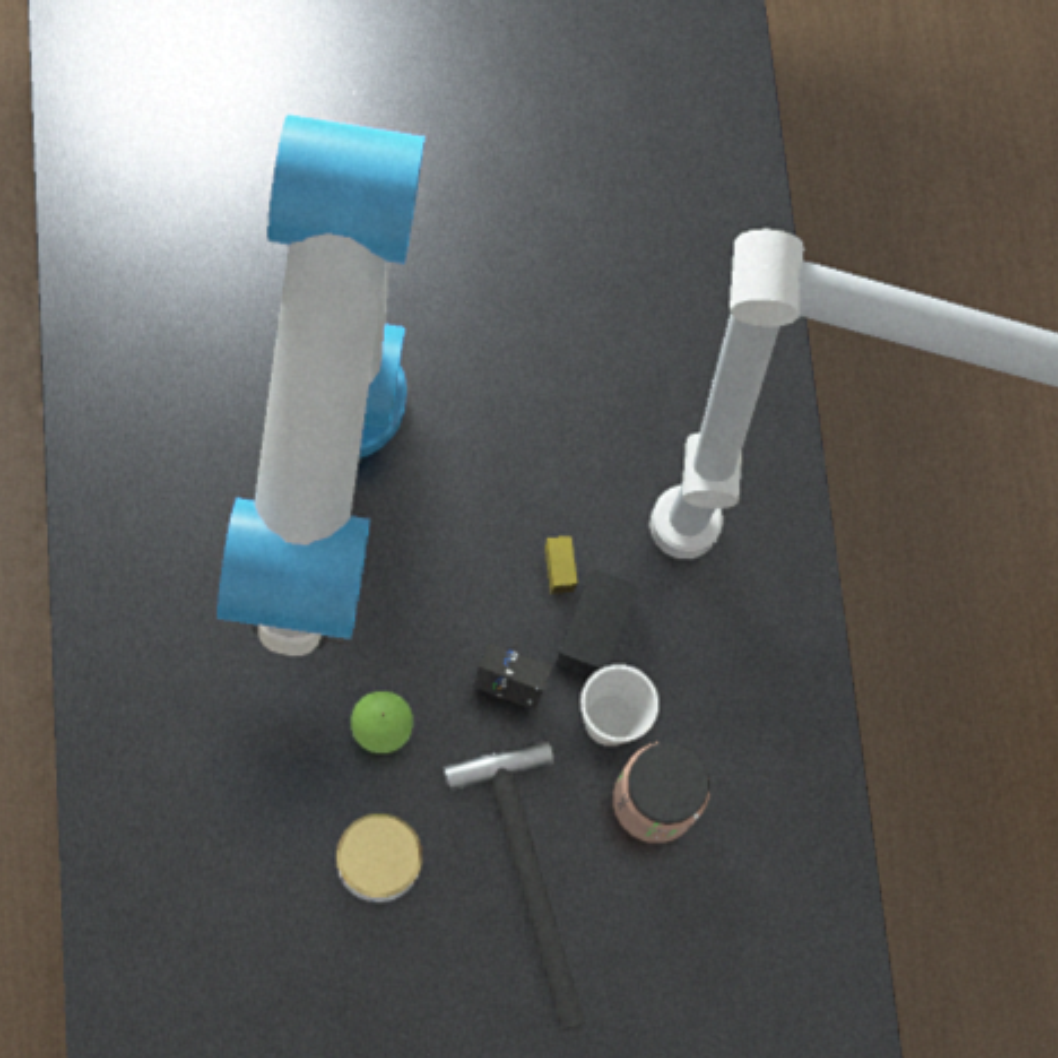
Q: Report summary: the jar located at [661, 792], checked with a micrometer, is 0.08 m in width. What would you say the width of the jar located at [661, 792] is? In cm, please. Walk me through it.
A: Physical size ≈ 8.0 cm, as given
So the width is 8.0 cm.
